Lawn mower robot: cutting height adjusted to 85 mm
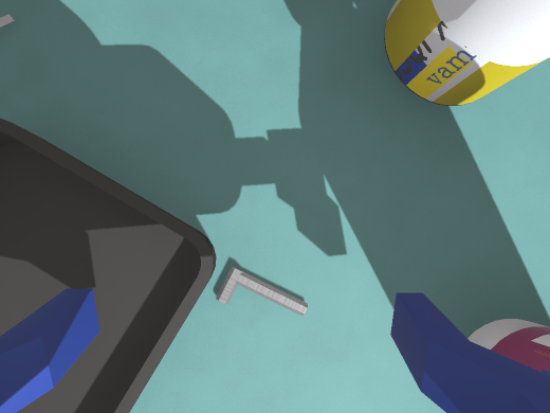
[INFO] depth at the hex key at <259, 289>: 139 mm
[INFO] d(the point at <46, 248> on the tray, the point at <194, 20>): 123 mm
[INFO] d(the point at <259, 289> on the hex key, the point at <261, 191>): 45 mm
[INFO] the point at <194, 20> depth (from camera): 154 mm
